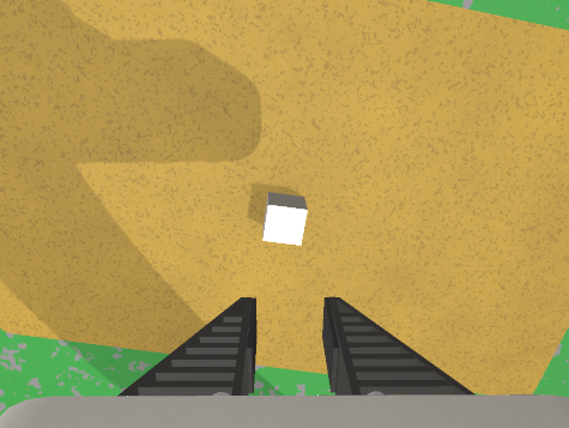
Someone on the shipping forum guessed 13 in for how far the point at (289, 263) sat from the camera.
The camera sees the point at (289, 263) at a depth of 11 in.
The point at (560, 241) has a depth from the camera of 11.1 in.
